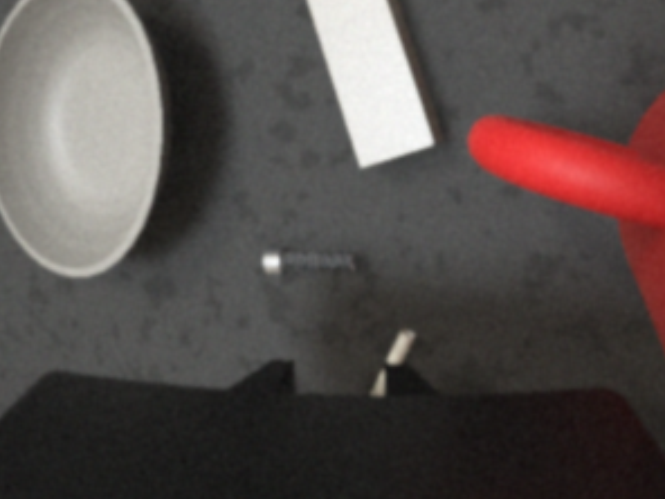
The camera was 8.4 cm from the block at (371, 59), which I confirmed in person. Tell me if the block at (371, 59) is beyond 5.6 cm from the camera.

Yes

